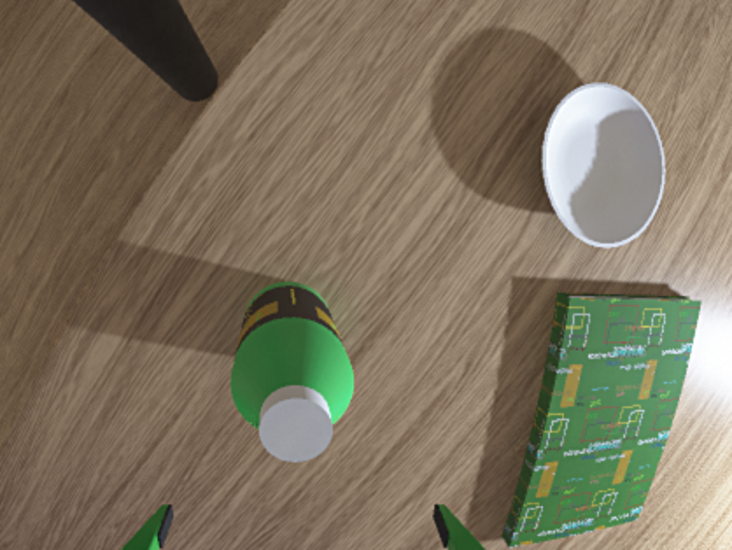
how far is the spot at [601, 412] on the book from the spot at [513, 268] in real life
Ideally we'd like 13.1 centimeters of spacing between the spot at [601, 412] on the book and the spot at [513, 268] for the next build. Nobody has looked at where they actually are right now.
approximately 15.8 centimeters
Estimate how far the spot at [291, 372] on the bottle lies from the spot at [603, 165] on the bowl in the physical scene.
approximately 30 centimeters
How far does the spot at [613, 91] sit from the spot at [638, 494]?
approximately 38.5 centimeters
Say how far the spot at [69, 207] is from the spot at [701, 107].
approximately 106.2 centimeters
